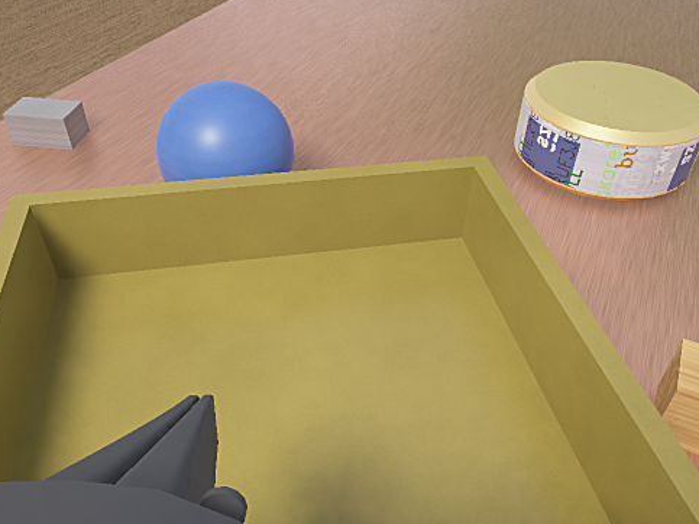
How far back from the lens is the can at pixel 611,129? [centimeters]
27 centimetres
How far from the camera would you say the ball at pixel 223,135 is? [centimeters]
24 centimetres
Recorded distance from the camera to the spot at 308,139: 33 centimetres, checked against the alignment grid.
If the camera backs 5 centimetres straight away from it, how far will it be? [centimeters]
38 centimetres
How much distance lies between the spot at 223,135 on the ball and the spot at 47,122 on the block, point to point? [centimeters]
13 centimetres
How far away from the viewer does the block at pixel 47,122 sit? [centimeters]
31 centimetres
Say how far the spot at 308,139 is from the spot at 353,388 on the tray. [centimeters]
17 centimetres
